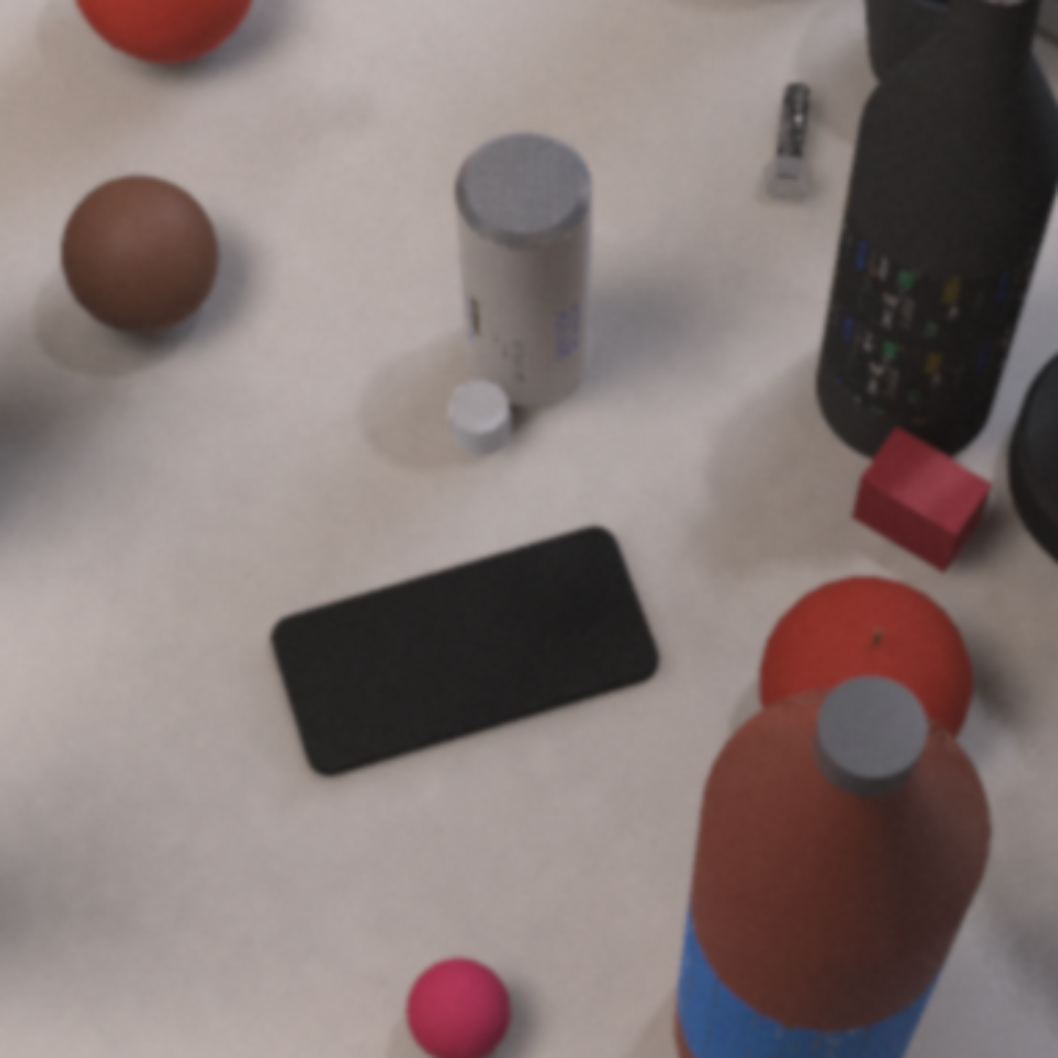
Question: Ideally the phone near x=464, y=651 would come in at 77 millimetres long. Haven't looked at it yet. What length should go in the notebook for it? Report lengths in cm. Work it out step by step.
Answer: Depth ~ 107.2 cm
Opposite edges: (291, 702), (636, 597)
Size in pixels = sqrt((636 - 291)**2 + (702 - 597)**2) = 361 px
Focal length ~ 2650 px
True size = depth * size in pixels / focal length = 107.2 * 361 / 2650 = 14.6 cm
